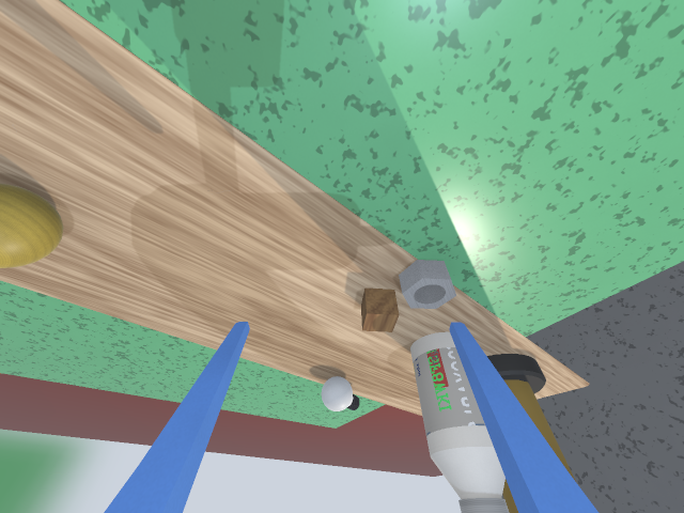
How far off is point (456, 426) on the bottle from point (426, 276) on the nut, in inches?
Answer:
about 4.6 inches
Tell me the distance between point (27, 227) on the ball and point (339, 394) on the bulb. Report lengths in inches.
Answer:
about 10.8 inches
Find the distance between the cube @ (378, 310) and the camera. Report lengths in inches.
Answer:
about 7.4 inches
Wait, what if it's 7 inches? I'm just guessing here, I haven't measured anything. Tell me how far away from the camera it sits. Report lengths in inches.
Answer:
about 7.4 inches
